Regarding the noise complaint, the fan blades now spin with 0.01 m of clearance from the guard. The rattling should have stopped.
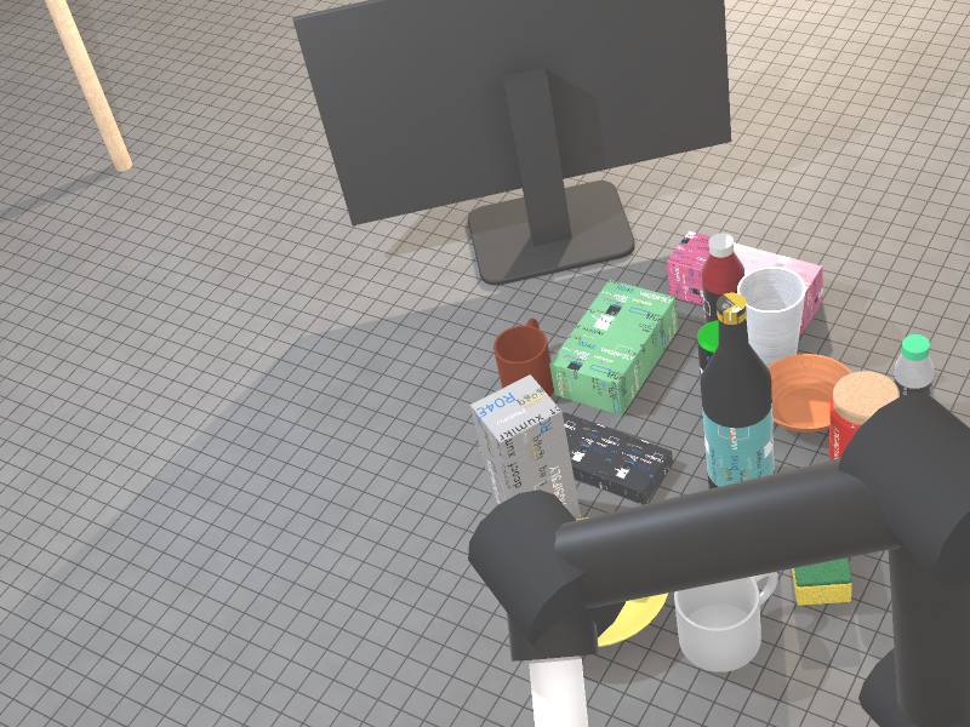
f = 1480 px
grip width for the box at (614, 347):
0.11 m
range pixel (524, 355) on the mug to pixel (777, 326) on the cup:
0.33 m
